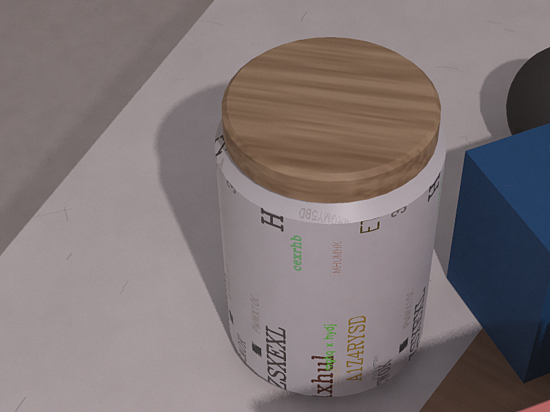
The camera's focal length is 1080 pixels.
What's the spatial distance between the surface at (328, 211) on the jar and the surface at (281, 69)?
65 millimeters.
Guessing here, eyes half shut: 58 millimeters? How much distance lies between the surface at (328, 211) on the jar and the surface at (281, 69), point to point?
65 millimeters.
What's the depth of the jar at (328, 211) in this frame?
387 millimeters.
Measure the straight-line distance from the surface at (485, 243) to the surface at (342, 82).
108 millimeters.
